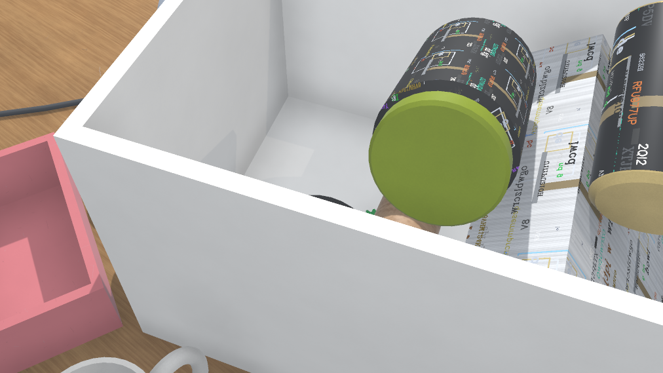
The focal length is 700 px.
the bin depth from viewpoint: 54.4 centimetres
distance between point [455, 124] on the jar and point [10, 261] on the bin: 38.8 centimetres
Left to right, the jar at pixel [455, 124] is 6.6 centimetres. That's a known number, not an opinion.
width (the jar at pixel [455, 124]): 6.6 centimetres
